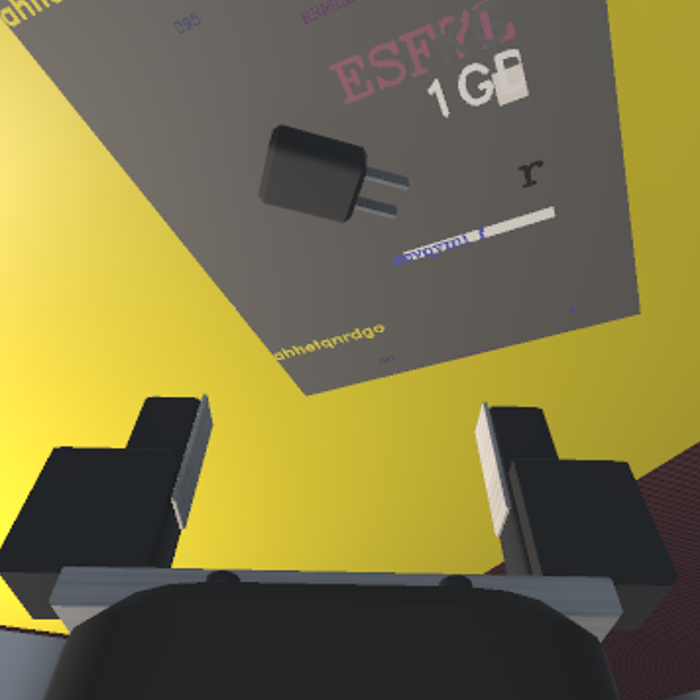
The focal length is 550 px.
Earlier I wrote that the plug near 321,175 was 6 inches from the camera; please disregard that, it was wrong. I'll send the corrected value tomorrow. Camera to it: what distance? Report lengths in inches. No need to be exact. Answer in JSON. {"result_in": 7}
